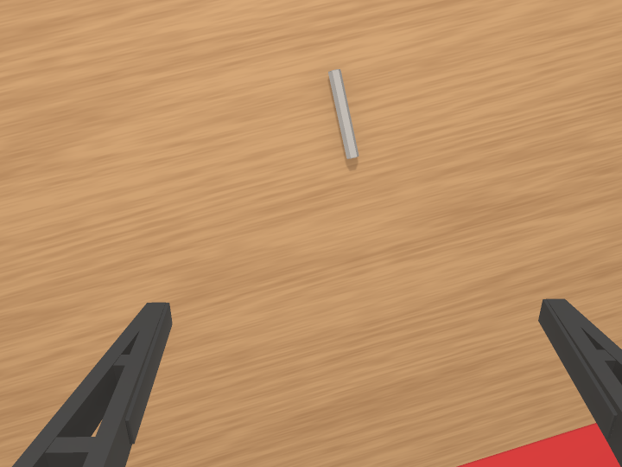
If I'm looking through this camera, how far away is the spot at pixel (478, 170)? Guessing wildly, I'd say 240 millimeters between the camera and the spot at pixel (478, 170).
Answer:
288 millimeters
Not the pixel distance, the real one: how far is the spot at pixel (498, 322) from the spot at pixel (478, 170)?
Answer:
77 millimeters
